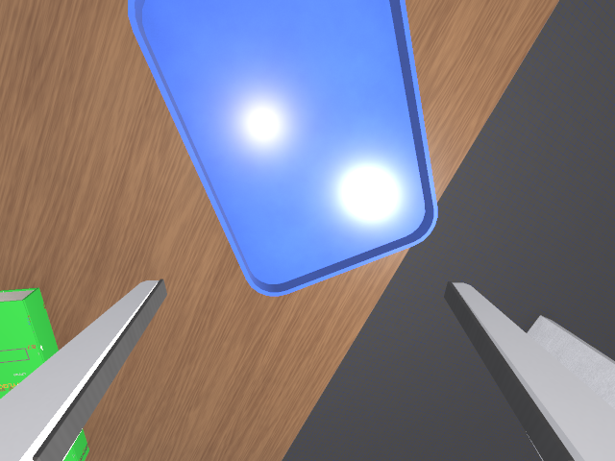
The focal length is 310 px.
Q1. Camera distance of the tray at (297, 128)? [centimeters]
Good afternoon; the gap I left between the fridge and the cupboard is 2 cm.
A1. I'd estimate 31.8 centimeters.

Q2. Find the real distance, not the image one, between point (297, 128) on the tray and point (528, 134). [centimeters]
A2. It's about 111.3 centimeters.

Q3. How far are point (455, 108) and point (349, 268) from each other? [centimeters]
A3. My estimate is 21.6 centimeters.

